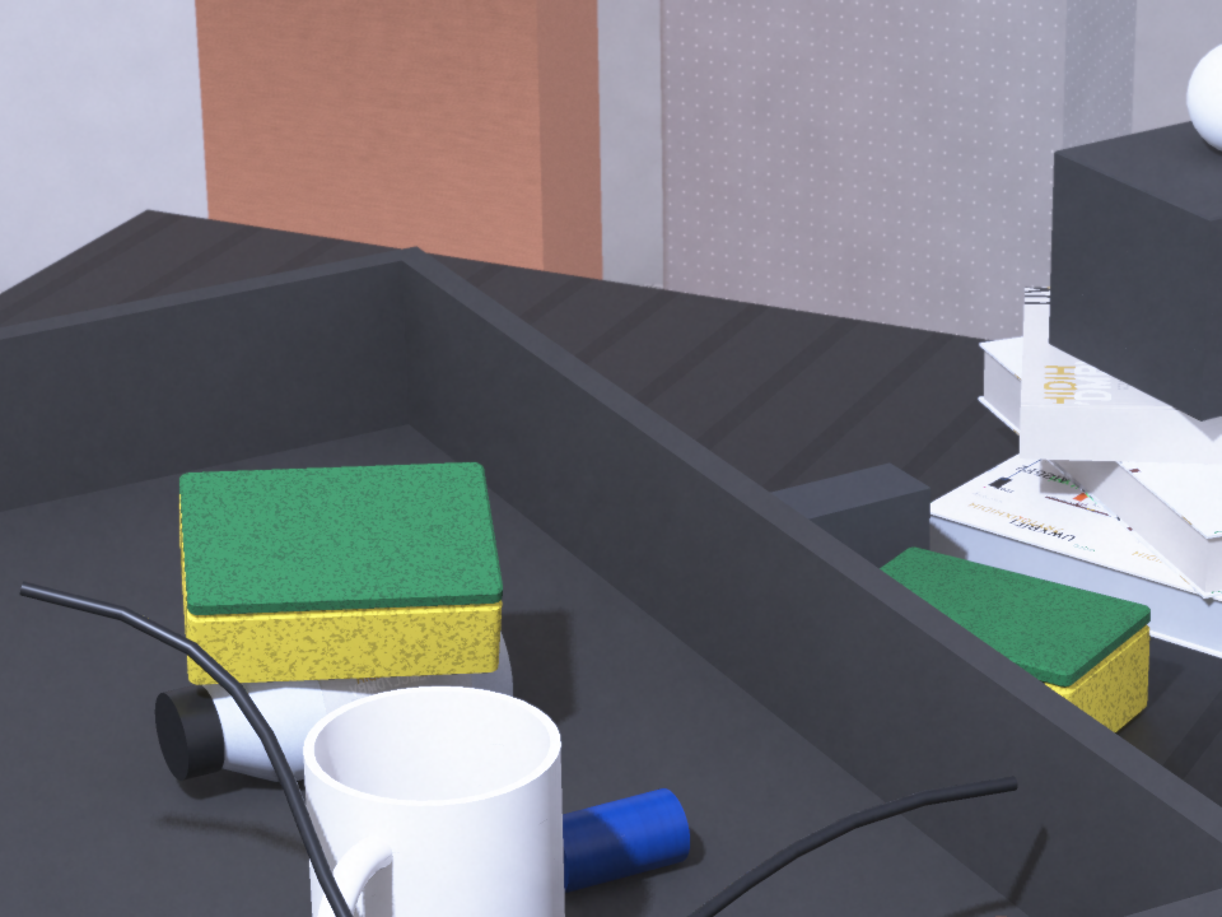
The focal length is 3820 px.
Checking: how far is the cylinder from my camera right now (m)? about 1.21 m
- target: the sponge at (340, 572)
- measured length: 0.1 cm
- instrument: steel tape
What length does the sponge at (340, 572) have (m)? Roughly 0.1 m. The 0.1 cm figure must have the wrong number or unit.
